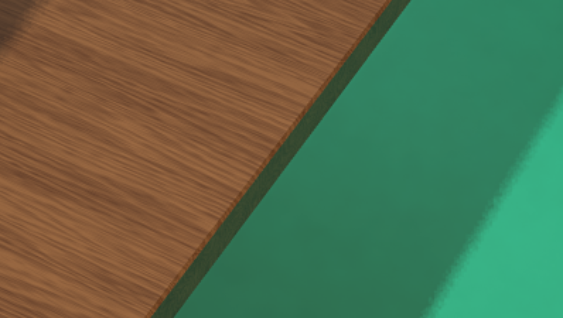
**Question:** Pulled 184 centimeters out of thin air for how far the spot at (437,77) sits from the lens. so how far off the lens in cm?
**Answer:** 186 centimeters

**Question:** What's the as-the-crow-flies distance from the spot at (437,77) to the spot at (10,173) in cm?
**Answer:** 102 centimeters

